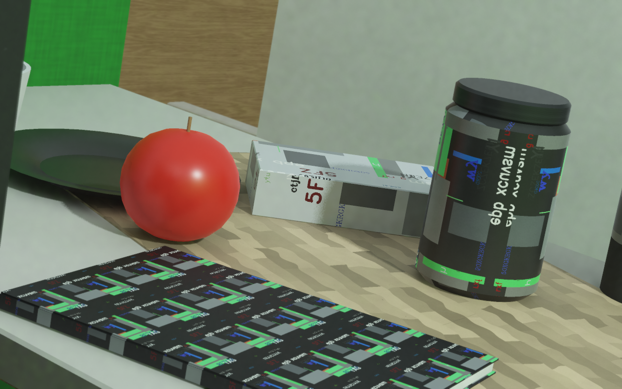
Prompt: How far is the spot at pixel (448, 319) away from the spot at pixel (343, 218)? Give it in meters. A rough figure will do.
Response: approx. 0.19 meters

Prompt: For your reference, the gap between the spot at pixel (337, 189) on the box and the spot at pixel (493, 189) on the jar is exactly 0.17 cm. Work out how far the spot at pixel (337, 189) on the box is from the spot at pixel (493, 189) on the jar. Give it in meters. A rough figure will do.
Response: Roughly 0.17 meters. The 0.17 cm figure must have the wrong number or unit.

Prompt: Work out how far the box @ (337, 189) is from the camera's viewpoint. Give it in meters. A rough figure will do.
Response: approx. 1.16 meters

